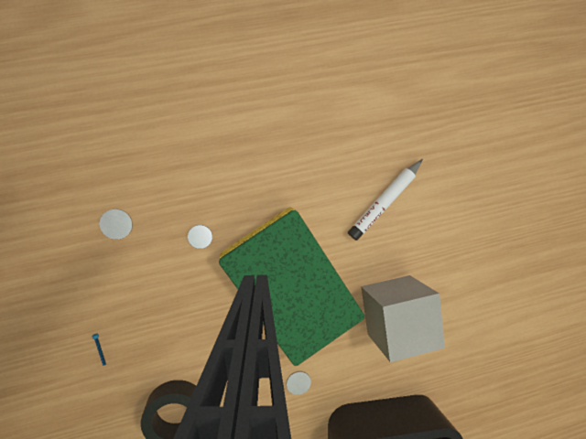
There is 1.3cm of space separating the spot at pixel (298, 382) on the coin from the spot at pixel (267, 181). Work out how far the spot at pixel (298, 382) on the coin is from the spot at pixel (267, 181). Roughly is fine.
I think there's been a mix-up: it looks like 18cm, not 1.3cm.
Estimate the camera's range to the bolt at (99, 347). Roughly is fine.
28cm
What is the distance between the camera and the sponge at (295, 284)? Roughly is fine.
28cm
